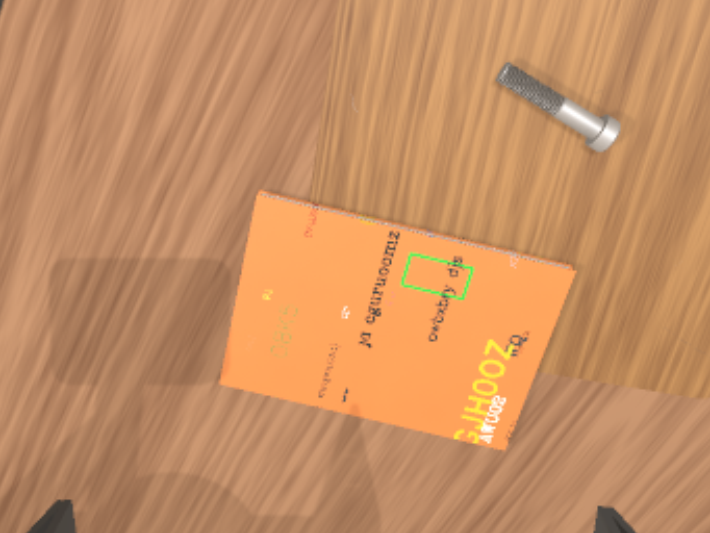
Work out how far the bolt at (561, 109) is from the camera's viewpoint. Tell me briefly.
Roughly 41.4 centimeters.
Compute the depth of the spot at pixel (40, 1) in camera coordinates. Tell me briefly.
Approximately 41.5 centimeters.
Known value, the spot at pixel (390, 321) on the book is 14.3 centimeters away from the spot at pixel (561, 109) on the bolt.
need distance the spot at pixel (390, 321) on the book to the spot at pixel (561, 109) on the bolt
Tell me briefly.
Using the given value, 14.3 centimeters.
